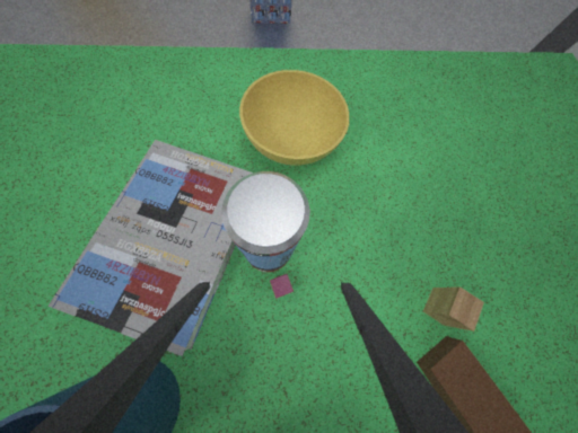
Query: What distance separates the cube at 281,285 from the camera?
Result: roughly 23.2 cm
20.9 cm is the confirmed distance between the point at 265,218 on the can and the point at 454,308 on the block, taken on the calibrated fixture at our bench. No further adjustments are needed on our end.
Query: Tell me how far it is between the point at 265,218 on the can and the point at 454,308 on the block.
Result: 20.9 cm
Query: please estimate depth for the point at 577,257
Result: roughly 28.7 cm
